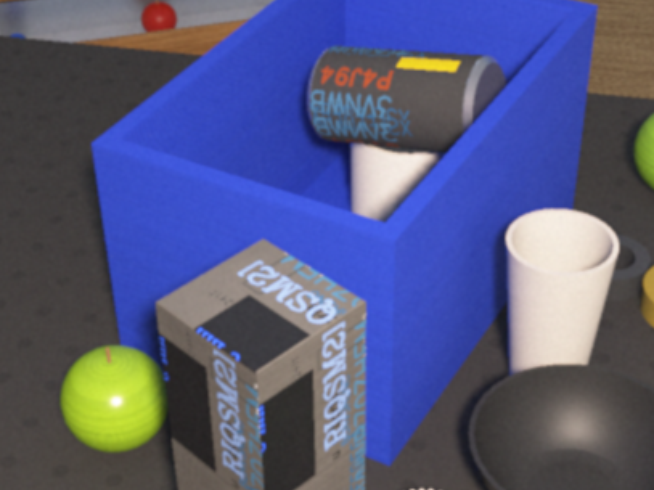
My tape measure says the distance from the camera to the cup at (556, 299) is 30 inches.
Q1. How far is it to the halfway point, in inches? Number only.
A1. 15

